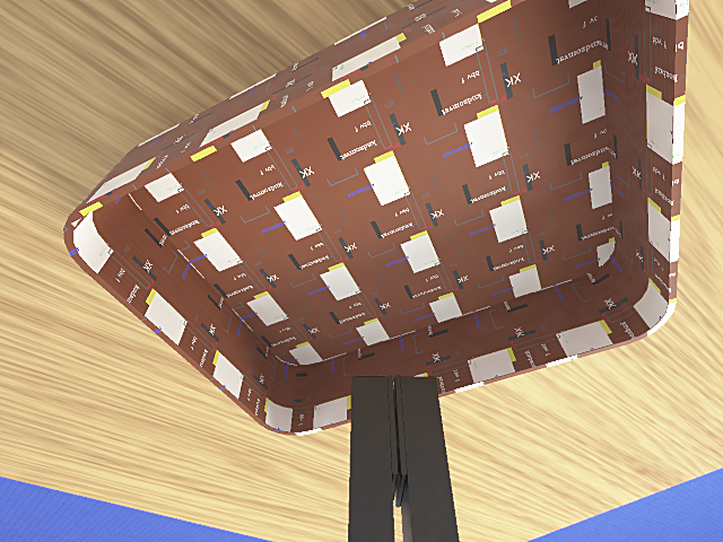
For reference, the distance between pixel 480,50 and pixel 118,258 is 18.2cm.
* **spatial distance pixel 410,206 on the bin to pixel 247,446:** 27.5cm.
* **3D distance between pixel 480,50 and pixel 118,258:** 18.2cm.
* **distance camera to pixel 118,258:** 19.2cm.
